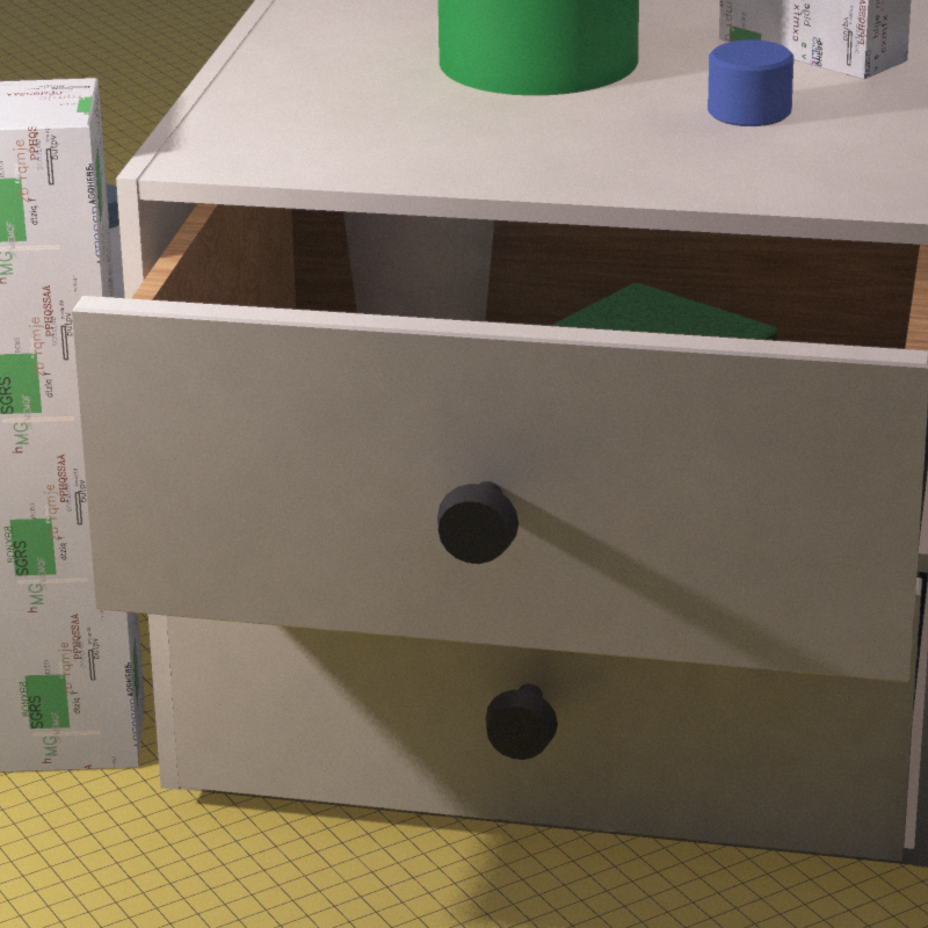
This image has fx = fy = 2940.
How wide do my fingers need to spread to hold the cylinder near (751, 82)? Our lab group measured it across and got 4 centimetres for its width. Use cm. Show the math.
True size ≈ 4.0 cm (from the question)
So the width is 4.0 cm.
